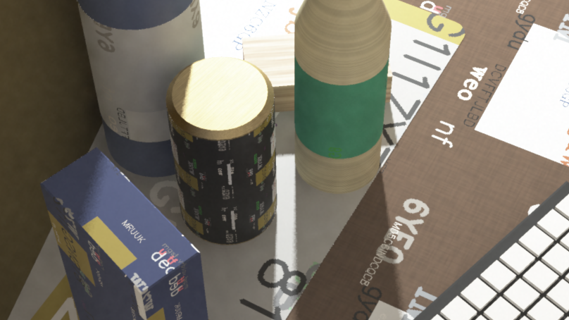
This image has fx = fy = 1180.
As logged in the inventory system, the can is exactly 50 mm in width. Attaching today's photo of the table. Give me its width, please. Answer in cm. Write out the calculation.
Actual size = 5.0 cm (your figure)
No estimate is needed, so the answer is 5.0 cm.
